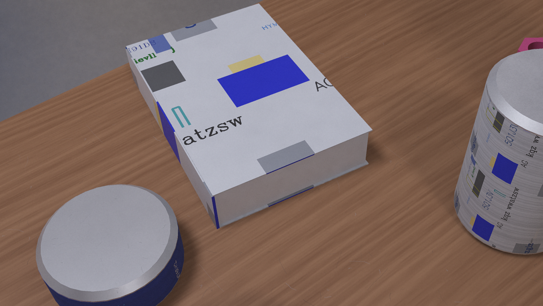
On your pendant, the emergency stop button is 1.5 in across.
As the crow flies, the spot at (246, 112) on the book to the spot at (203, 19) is 64.8 in.
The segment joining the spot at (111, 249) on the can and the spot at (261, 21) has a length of 9.4 in.
